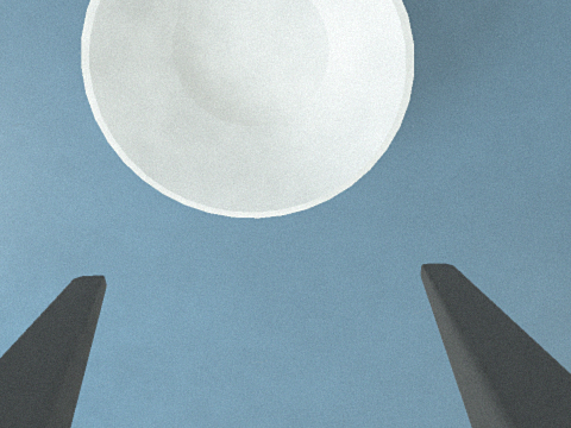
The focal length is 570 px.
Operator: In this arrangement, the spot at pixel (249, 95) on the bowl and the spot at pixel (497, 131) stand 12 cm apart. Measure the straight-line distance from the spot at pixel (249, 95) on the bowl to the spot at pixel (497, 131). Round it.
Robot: 12 cm
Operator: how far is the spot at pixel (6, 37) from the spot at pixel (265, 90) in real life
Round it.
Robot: 12 cm
